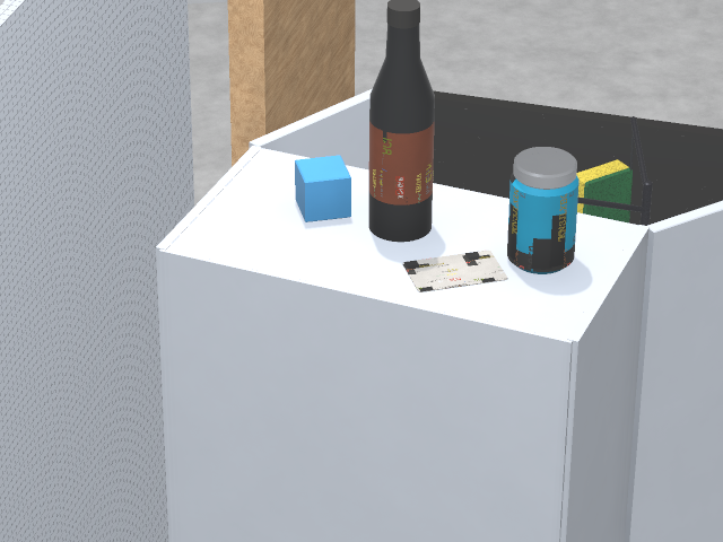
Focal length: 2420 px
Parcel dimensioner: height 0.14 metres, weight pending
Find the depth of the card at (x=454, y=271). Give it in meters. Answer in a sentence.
The card at (x=454, y=271) sits 2.23 metres from the camera.
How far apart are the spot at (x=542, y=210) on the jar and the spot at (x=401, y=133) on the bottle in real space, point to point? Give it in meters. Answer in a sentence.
Going straight from the spot at (x=542, y=210) on the jar to the spot at (x=401, y=133) on the bottle covers 0.15 metres.
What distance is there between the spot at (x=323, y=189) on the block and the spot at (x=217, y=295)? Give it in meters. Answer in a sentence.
The segment joining the spot at (x=323, y=189) on the block and the spot at (x=217, y=295) has a length of 0.14 metres.
